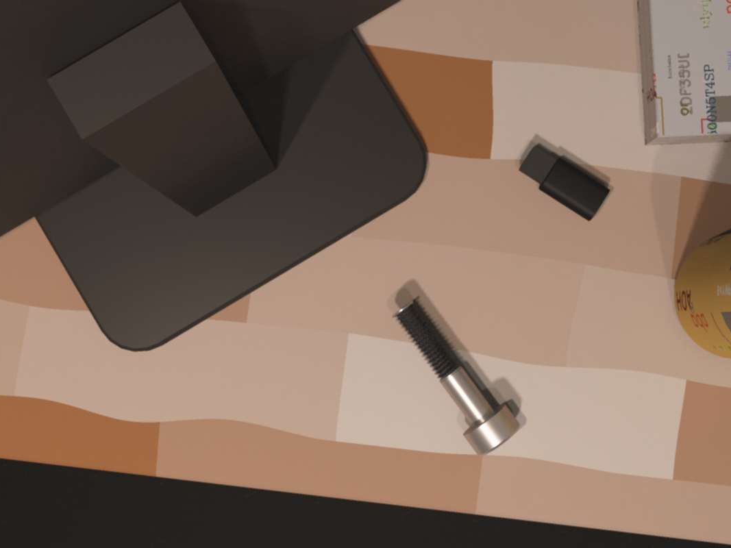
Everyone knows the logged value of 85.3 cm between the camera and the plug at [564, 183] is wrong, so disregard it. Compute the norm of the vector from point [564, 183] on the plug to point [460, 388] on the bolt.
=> They're about 13.5 cm apart.
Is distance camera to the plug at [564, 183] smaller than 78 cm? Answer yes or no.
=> yes
